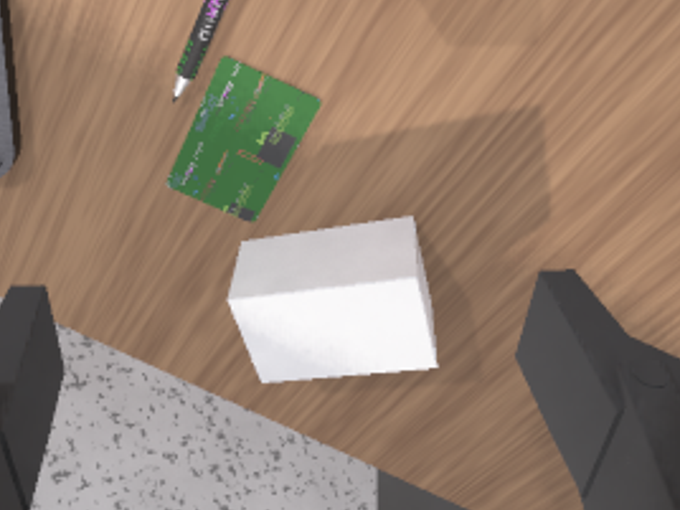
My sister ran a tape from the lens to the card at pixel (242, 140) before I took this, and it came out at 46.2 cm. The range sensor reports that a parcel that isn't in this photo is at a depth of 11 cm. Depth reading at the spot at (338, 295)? 45.9 cm.
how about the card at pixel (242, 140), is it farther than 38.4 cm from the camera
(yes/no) Yes.
